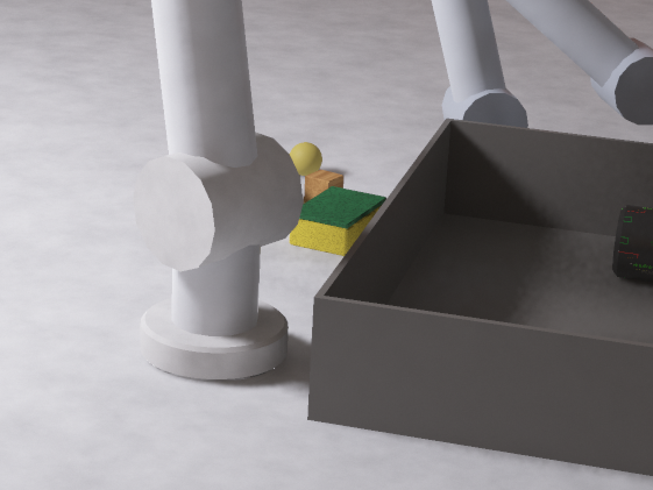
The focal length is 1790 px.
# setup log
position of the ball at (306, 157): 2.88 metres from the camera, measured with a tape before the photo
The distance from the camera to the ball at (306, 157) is 2.88 metres.
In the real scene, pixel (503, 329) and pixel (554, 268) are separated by 0.61 metres, point to point.
